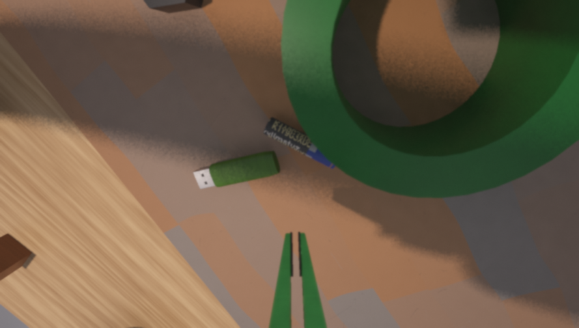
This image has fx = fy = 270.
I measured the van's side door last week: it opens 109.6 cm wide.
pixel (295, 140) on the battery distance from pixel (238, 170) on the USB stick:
4 cm.
